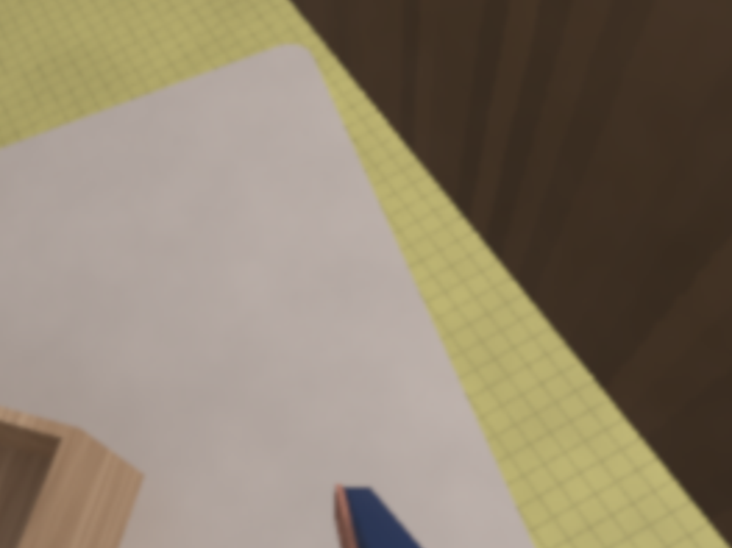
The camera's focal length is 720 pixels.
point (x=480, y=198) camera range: 120.2 cm
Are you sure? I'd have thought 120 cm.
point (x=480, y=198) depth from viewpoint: 120.2 cm
